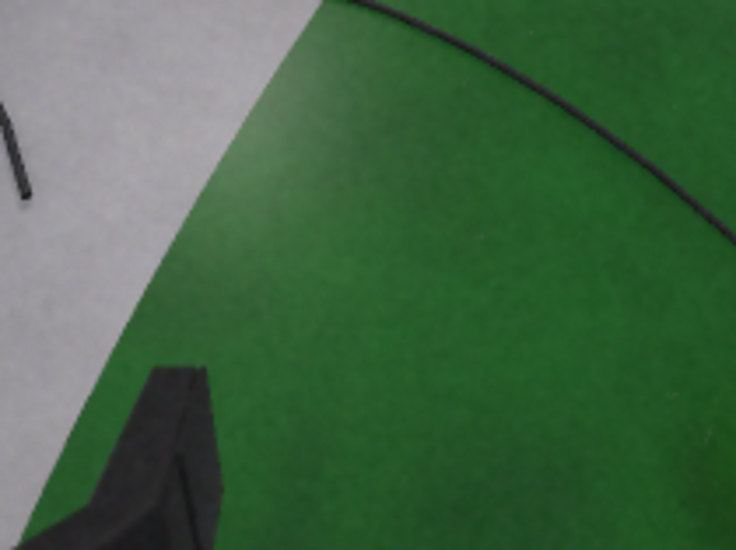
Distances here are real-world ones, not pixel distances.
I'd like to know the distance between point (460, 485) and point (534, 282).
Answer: 68mm
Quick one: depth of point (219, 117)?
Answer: 212mm
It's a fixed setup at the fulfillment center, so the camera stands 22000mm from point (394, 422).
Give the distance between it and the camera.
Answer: I think there's been a mix-up: it looks like 181mm, not 22000mm.
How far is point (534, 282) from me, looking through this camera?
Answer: 215mm
